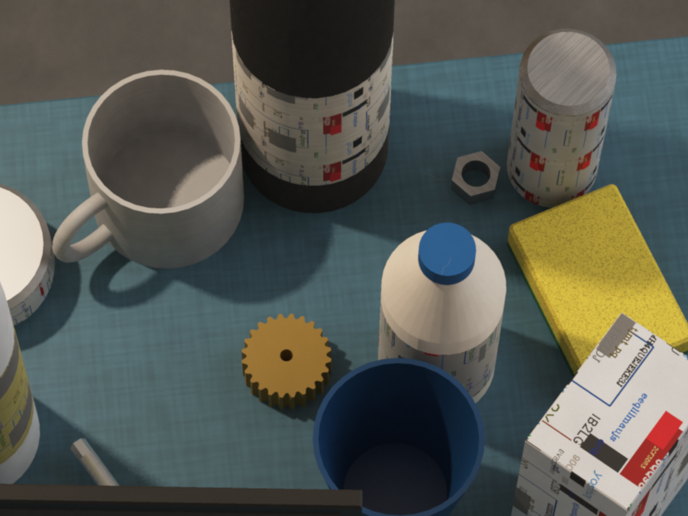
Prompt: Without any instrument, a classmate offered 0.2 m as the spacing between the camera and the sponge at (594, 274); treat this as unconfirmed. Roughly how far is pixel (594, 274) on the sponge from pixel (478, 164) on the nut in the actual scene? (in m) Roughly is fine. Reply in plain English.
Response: It comes to 0.1 m.

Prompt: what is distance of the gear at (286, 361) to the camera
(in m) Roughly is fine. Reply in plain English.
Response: Estimated at 1.7 m.

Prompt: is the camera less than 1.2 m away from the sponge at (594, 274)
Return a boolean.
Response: False

